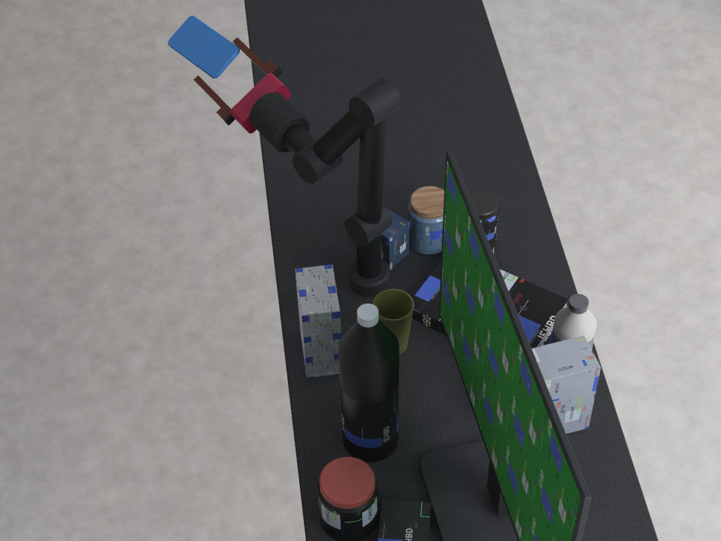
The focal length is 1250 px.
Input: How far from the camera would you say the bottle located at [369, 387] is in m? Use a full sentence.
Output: The camera is separated from the bottle located at [369, 387] by 1.8 metres.
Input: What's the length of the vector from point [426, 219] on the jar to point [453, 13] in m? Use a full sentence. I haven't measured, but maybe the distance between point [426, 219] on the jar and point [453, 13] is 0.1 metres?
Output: As the crow flies, point [426, 219] on the jar to point [453, 13] is 0.7 metres.
